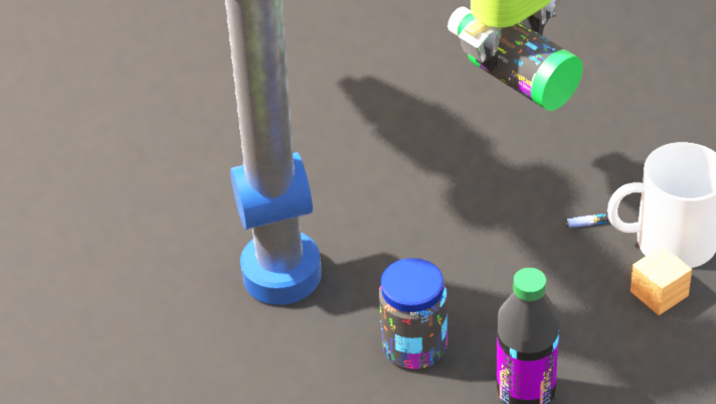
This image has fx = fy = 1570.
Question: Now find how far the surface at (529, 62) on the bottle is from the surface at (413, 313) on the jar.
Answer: 0.9 ft

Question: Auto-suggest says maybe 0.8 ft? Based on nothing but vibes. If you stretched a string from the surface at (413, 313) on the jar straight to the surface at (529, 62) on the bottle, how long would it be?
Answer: 0.9 ft

